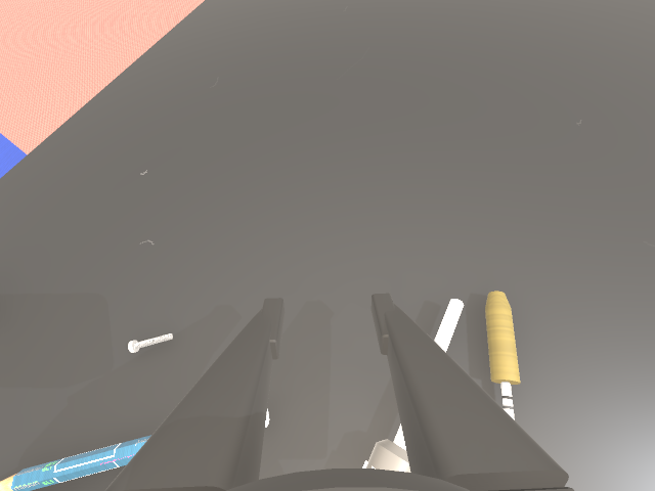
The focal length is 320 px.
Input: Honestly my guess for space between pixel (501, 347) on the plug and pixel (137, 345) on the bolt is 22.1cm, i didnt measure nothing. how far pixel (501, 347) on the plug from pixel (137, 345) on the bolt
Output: The distance is about 16.2cm.
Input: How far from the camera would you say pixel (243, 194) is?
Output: Its depth is about 19.8cm.
